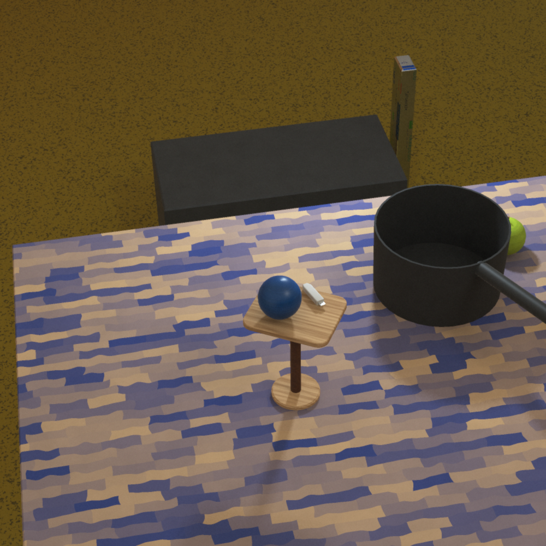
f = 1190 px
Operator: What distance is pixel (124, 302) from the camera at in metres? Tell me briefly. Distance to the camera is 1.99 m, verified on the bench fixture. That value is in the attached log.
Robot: It's 1.99 m, as stated.
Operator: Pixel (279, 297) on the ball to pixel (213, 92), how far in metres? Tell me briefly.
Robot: I get 2.87 m.
